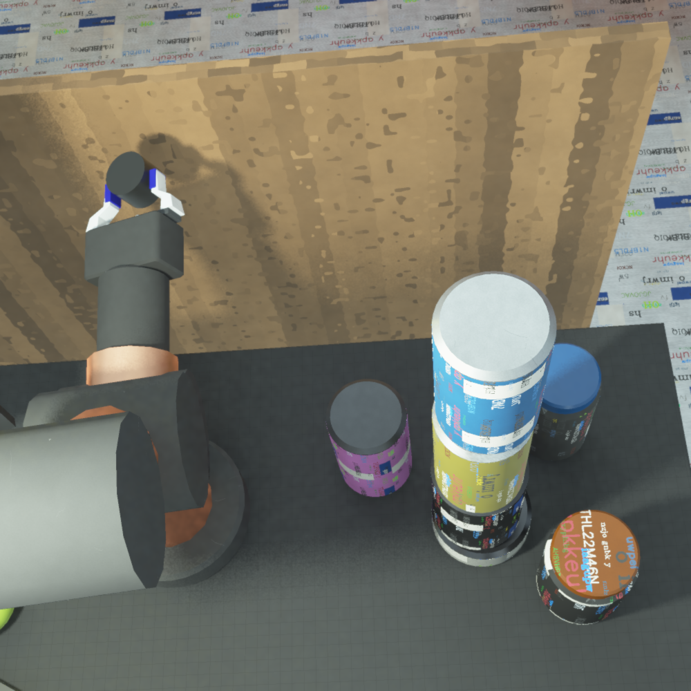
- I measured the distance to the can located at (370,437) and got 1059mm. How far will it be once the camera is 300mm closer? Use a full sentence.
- It works out to 759mm.
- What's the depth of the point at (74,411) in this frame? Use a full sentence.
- The distance between the lens and the point at (74,411) is 955mm.
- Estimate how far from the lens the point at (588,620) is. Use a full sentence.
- The distance from the camera to the point at (588,620) is 1080mm.
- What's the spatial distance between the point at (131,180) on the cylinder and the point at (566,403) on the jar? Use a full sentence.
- The segment joining the point at (131,180) on the cylinder and the point at (566,403) on the jar has a length of 597mm.
